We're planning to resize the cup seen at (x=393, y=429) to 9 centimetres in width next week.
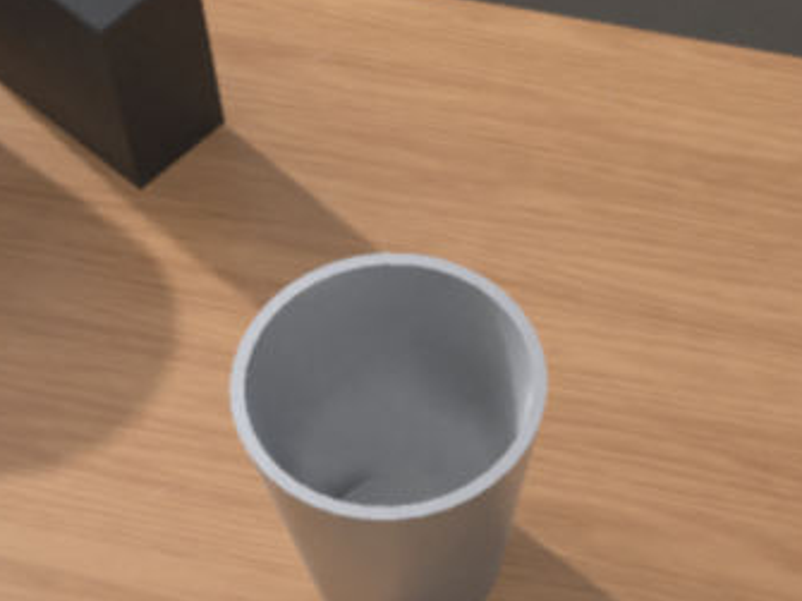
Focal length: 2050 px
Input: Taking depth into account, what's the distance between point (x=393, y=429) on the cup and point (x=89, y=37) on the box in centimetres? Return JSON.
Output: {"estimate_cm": 12.8}
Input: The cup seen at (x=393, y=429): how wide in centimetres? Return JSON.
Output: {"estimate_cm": 6.6}
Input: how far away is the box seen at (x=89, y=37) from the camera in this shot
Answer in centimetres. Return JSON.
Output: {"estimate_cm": 52.3}
